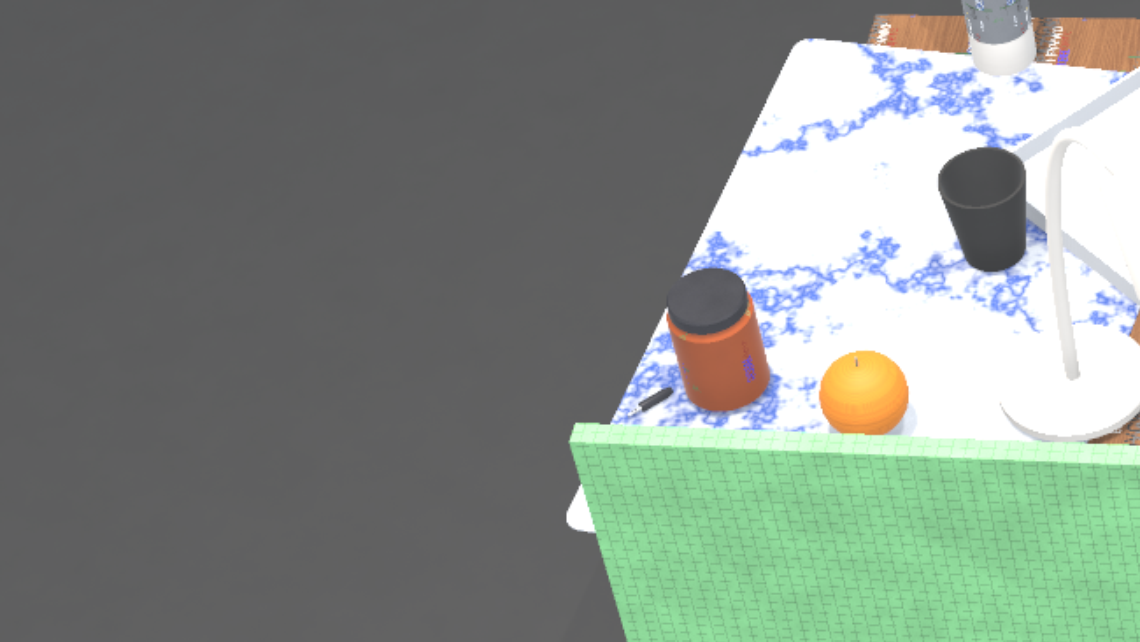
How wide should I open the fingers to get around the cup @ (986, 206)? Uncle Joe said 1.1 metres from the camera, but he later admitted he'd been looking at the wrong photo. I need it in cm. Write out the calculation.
Distance from the camera ~ 398.4 cm
Endpoints: (946, 209), (1025, 209)
Size in pixels = 1025 - 946 = 79 px
Focal length ~ 4570 px
True size = distance from the camera * size in pixels / focal length = 398.4 * 79 / 4570 = 6.9 cm
